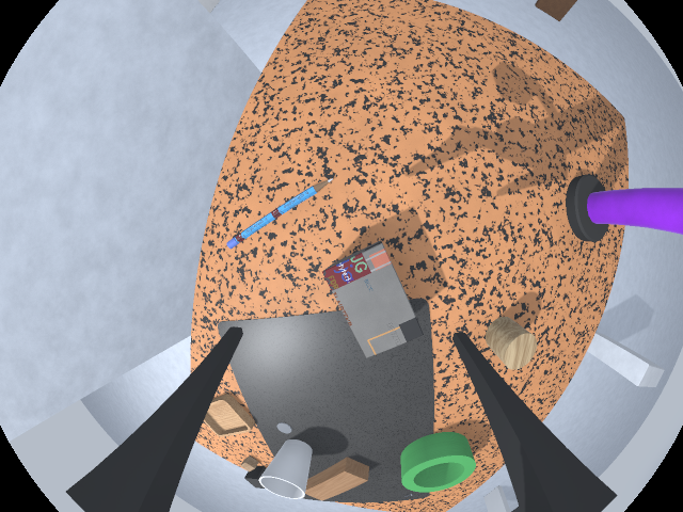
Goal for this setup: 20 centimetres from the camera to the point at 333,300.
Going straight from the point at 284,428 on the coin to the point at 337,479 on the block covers 12.6 centimetres.
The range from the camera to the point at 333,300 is 25.9 centimetres.
